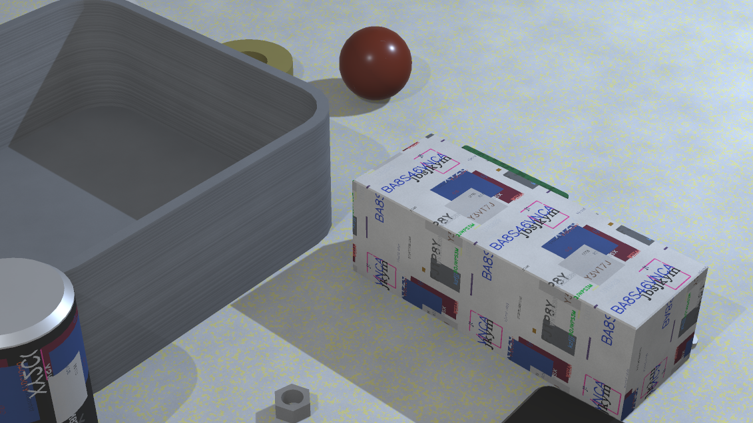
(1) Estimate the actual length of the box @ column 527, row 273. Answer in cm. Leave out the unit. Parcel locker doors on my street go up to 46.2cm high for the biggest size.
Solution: 22.3
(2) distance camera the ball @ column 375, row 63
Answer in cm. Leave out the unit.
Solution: 95.2
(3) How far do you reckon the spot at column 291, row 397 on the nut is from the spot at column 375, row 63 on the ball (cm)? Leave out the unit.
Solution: 32.1
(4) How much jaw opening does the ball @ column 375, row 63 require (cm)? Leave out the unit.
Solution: 5.3
